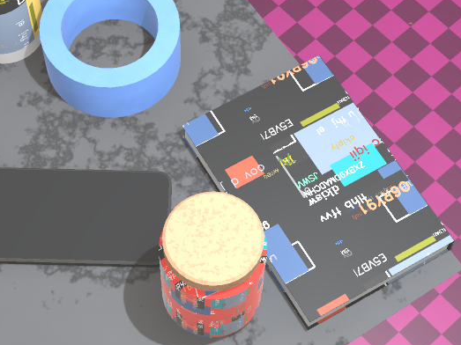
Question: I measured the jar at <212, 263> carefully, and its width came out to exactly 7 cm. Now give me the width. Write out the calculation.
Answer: True size ≈ 7.0 cm (given)
There's nothing to calculate: the width is 7.0 cm.
